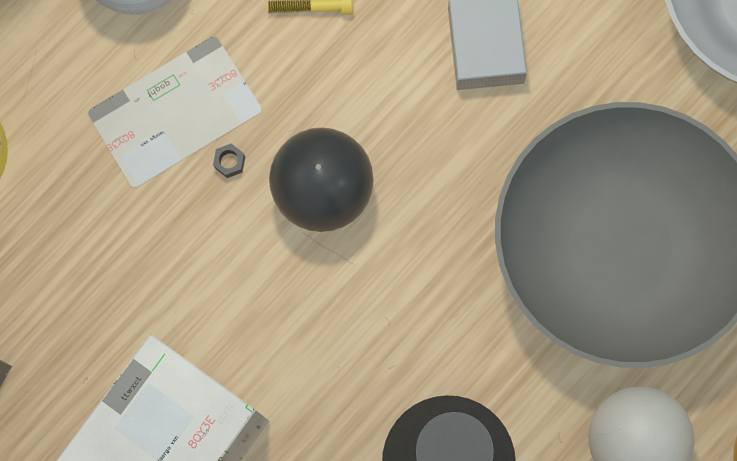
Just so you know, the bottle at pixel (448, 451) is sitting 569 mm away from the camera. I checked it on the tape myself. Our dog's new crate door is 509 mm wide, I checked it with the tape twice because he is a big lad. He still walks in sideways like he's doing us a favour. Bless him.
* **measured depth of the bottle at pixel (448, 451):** 569 mm
